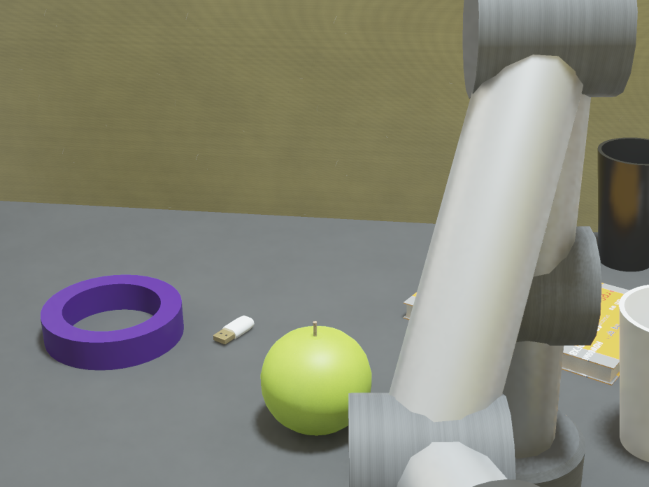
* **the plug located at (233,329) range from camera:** 80.9 centimeters.
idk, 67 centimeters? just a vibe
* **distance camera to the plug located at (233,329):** 80.9 centimeters.
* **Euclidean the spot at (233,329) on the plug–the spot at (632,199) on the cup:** 34.7 centimeters.
